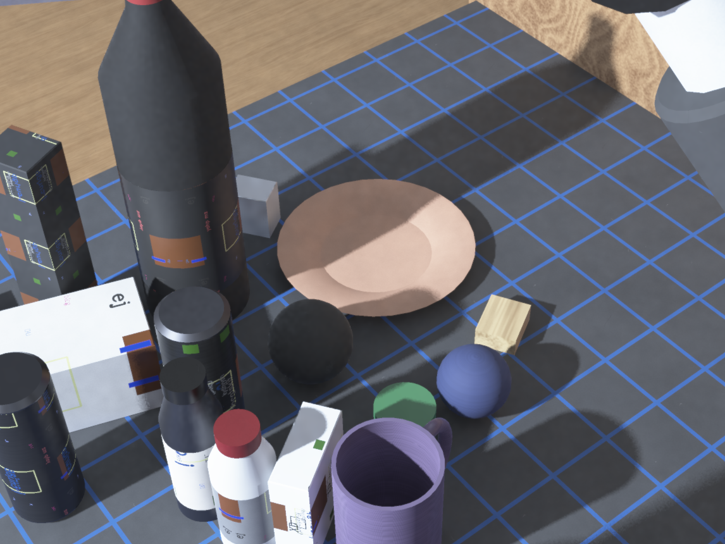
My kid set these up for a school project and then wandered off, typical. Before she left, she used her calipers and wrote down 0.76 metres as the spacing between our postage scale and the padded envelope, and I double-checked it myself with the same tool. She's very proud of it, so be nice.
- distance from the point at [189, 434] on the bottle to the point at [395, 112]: 0.5 metres
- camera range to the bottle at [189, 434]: 0.79 metres
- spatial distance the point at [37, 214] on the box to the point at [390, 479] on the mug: 0.32 metres
